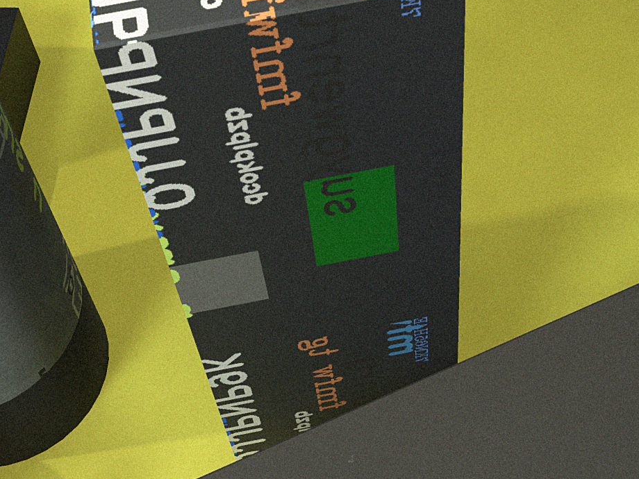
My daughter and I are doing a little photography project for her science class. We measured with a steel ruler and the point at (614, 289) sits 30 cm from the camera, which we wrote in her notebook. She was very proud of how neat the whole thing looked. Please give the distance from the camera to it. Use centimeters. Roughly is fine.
The depth is 30 cm.
